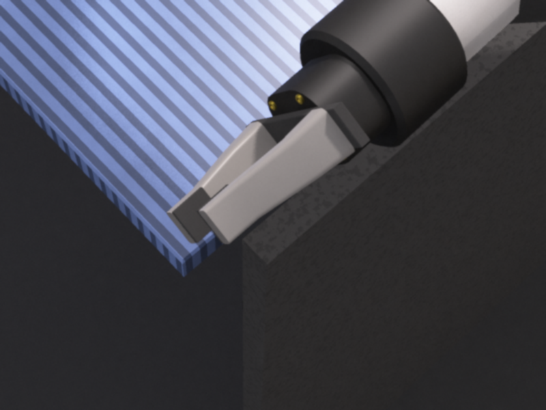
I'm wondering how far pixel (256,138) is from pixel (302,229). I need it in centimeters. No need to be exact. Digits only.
8

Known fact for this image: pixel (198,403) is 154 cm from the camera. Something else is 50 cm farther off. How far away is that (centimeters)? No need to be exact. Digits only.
204

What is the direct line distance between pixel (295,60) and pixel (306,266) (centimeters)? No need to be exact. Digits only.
25

